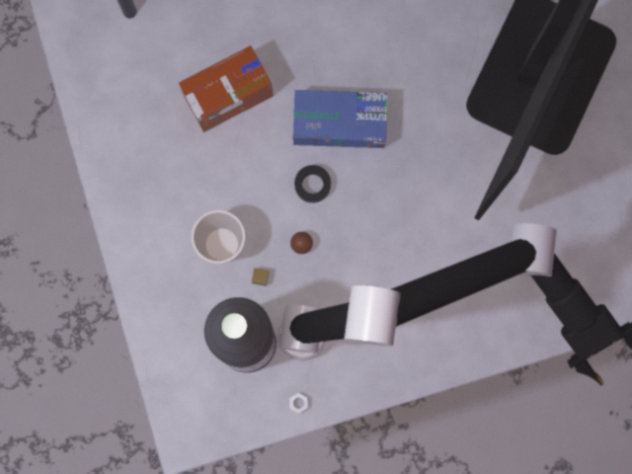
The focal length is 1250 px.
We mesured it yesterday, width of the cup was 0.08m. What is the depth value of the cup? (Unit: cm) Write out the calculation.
Real size ≈ 8.0 cm (your figure)
Edges: (192, 237), (244, 237)
Apparent size = 244 - 192 = 52 px
Distance from the camera = focal length × real size / apparent size = 1250 × 8.0 / 52 = 192.3 cm
